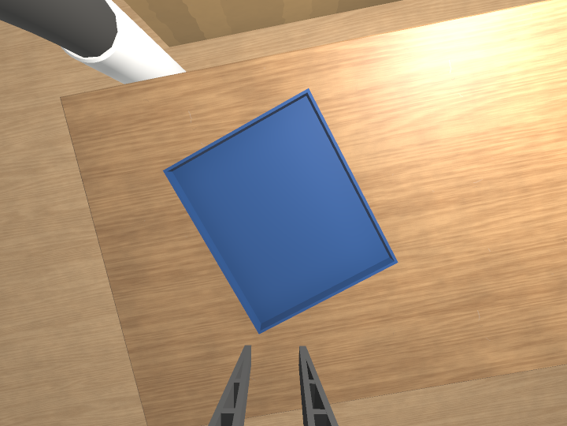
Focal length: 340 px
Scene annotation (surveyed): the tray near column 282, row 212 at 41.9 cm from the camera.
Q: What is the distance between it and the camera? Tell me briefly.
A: 41.9 cm, going by the figure you gave.
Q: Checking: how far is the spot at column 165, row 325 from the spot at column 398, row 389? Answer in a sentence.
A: It comes to 31.7 cm.
